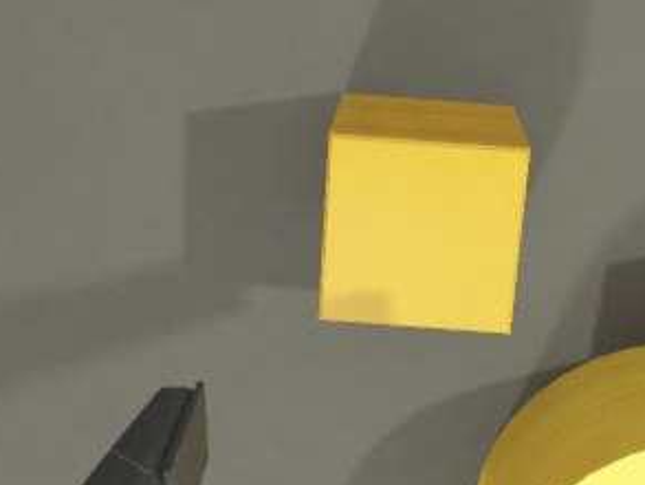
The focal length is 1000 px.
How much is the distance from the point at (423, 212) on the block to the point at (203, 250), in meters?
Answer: 0.078
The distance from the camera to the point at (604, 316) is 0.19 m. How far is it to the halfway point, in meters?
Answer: 0.095
